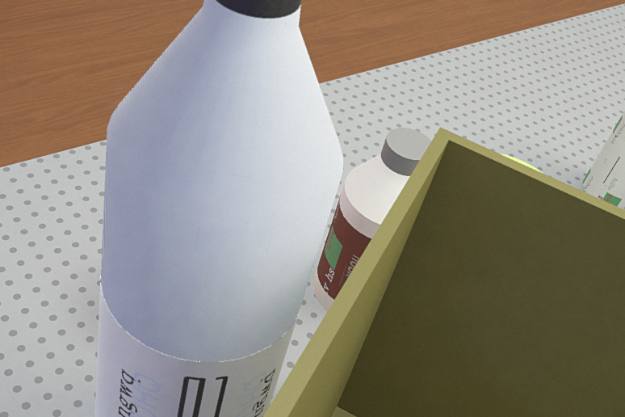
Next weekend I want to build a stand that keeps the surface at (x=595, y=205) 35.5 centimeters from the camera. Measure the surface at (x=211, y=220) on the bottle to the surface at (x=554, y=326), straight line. The 3D distance between the surface at (x=211, y=220) on the bottle and the surface at (x=554, y=326) comes to 20 centimeters.
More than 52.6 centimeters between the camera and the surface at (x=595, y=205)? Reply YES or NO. NO
